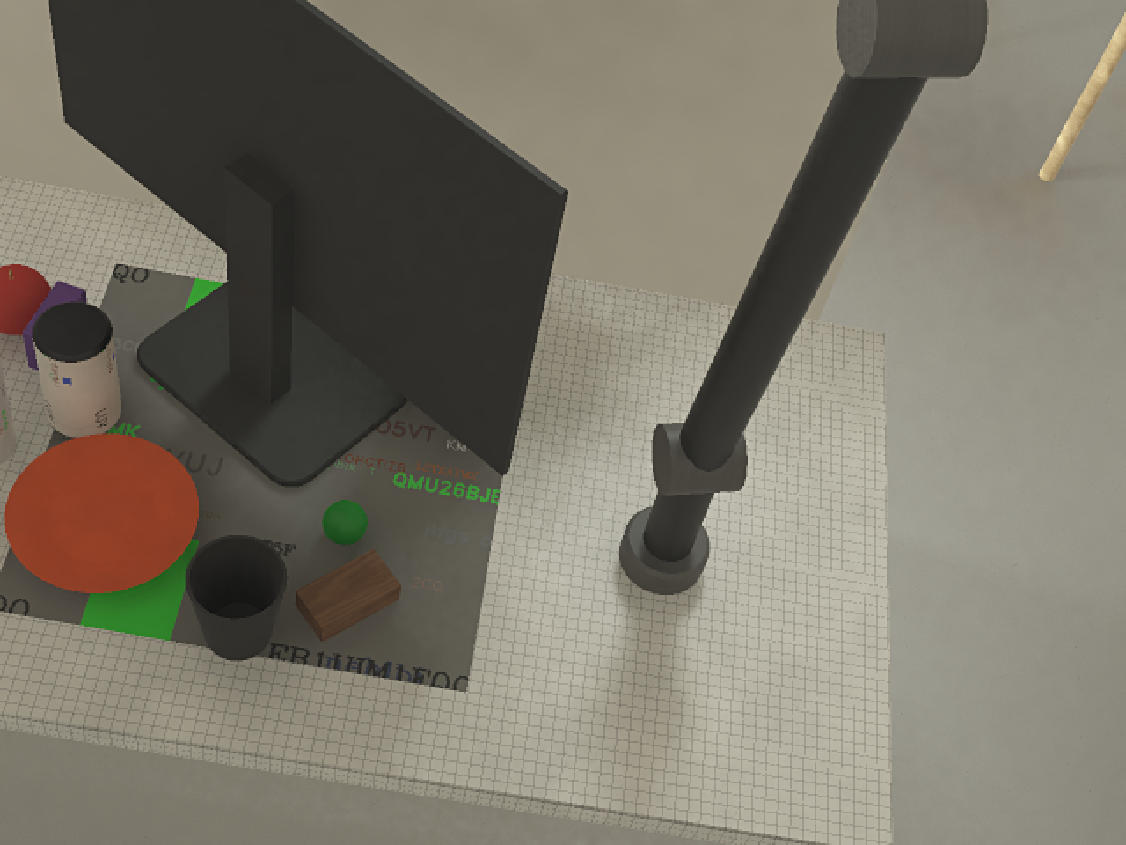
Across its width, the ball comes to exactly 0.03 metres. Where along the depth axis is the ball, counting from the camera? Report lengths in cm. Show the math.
Real size = 3.0 cm (as stated)
Edges: (322, 522), (366, 522)
Apparent size = 366 - 322 = 44 px
Focal length ≈ 1650 px
Distance = focal length * real size / apparent size = 1650 * 3.0 / 44 = 112.5 cm
